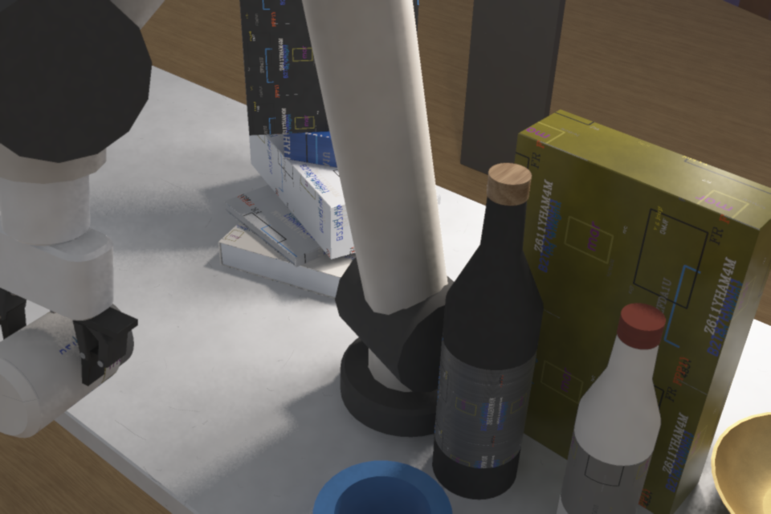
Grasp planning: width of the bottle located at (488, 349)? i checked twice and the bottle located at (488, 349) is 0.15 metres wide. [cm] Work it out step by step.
Physical size = 15.0 cm (as stated)
So the width is 15.0 cm.
